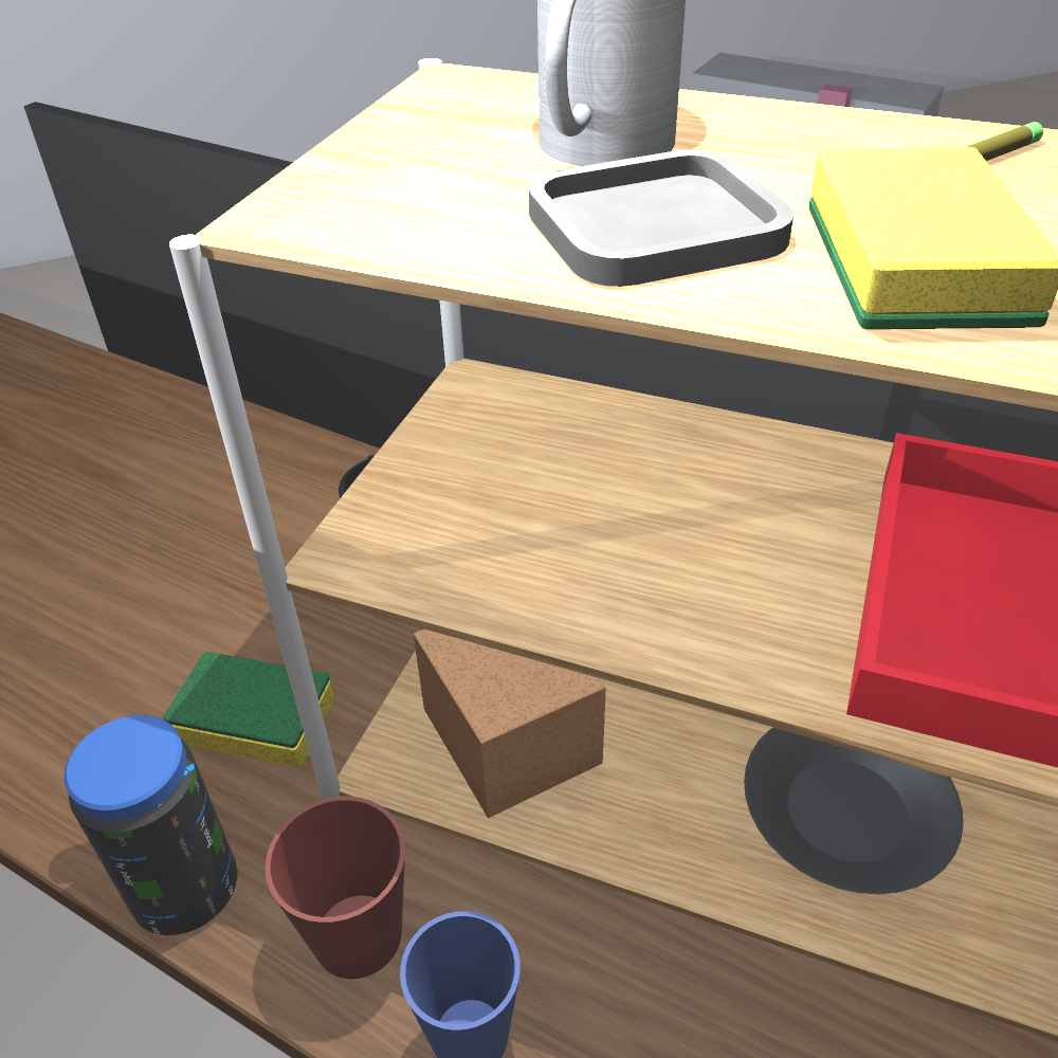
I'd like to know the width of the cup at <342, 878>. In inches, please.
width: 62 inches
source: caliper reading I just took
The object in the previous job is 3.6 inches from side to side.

It looks closer to 3.1 inches, so I'd double-check that 62 inches.

